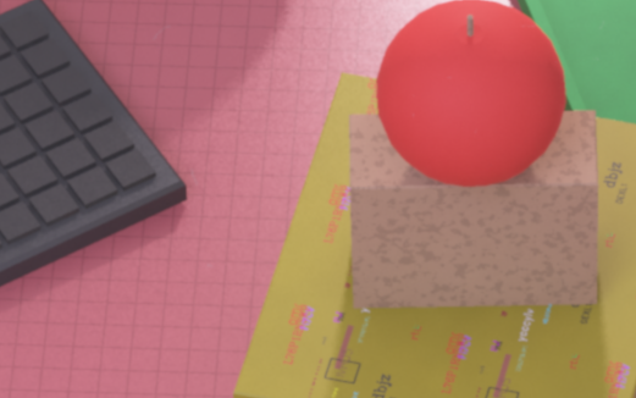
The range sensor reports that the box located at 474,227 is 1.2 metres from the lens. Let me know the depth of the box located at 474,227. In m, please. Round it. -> 1.2 metres.
